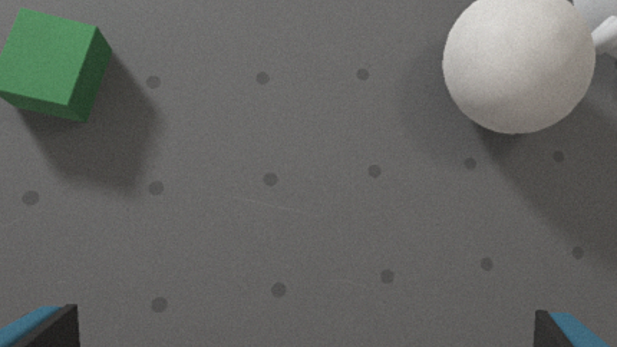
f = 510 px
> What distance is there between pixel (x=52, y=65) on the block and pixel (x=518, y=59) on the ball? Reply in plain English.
Looks like 7.3 inches.
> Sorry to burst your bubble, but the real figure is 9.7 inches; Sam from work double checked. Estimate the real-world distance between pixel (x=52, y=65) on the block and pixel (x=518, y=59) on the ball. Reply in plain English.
Straight line: 9.7 inches.
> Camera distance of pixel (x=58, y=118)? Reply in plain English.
It's 12.3 inches away.
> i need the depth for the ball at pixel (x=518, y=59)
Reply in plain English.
The camera is 10.2 inches from the ball at pixel (x=518, y=59).
